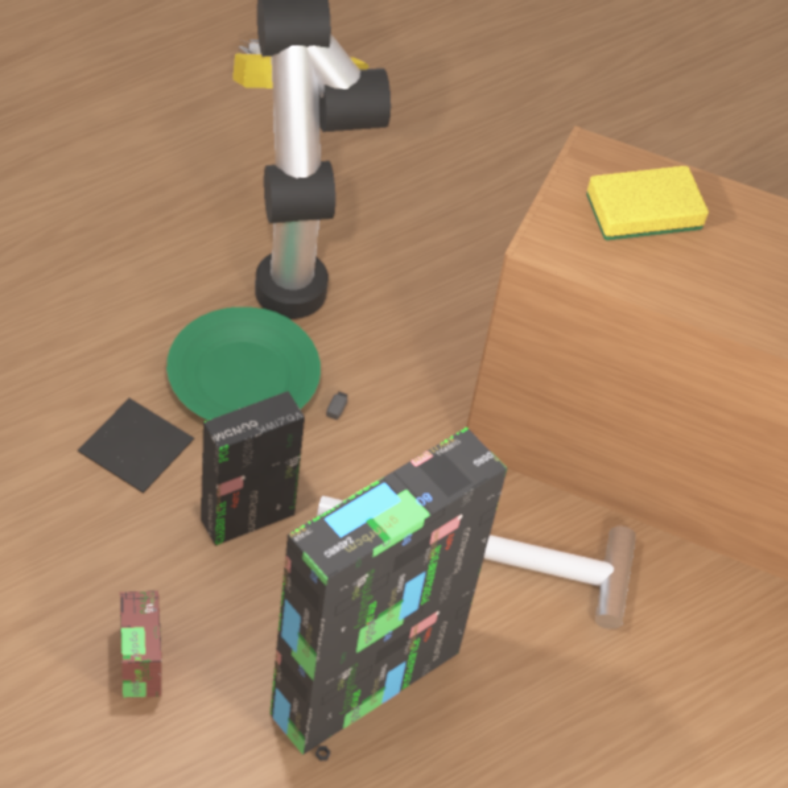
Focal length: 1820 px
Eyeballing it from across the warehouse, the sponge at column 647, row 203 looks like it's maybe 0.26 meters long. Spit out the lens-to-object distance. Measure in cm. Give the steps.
True size ≈ 10.4 cm
Endpoints: (592, 209), (701, 197)
Apparent size = sqrt((701 - 592)^2 + (209 - 197)^2) = 110 px
Distance from the camera = focal length * true size / apparent size = 1820 * 10.4 / 110 = 172.1 cm
